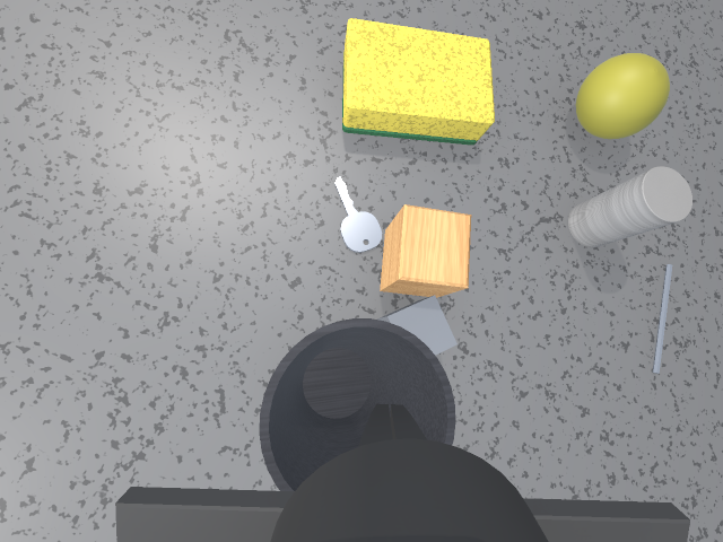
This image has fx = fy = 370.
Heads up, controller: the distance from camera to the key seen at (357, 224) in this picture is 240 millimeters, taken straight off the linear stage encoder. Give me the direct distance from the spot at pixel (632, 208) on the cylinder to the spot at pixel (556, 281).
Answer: about 66 millimeters
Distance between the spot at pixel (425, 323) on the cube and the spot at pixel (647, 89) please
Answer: about 212 millimeters
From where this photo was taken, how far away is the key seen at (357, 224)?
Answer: 240 millimeters
